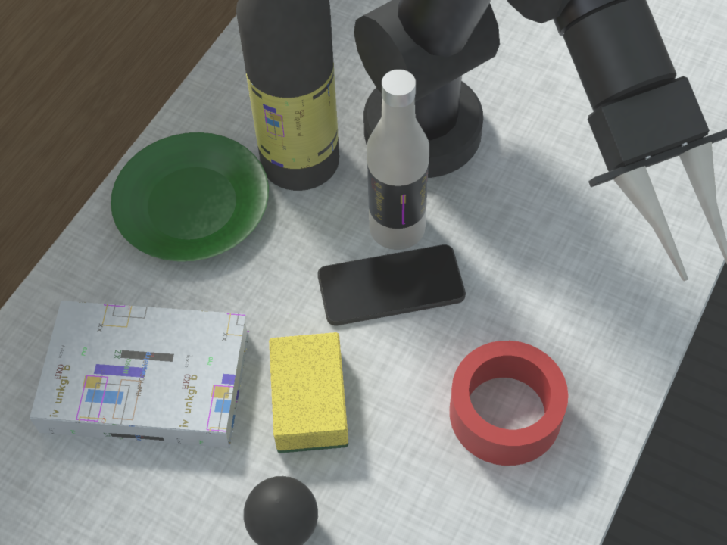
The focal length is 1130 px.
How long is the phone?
Along its longest axis, the phone measures 14.4 centimeters.

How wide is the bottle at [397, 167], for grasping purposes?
The width across the bottle at [397, 167] works out to 5.8 centimeters.

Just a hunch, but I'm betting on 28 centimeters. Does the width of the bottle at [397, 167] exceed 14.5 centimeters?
No

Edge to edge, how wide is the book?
In reality, the book is 13.3 centimeters wide.

